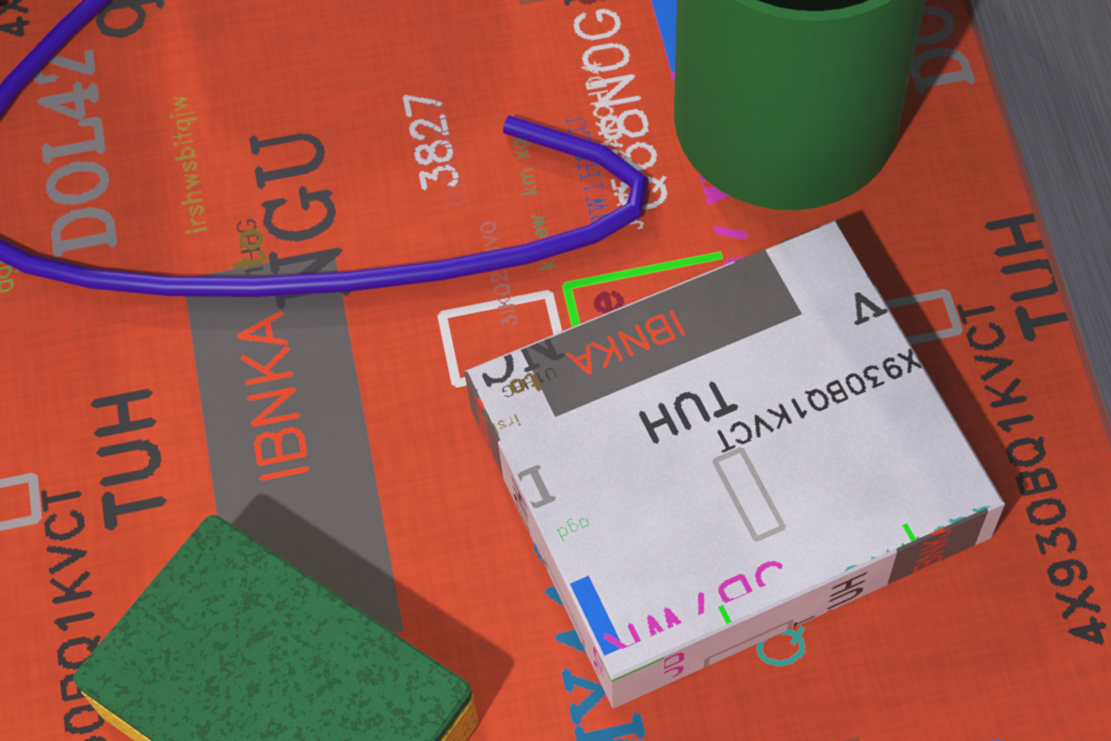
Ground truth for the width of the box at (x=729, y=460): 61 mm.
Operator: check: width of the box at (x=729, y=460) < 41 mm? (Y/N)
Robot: N
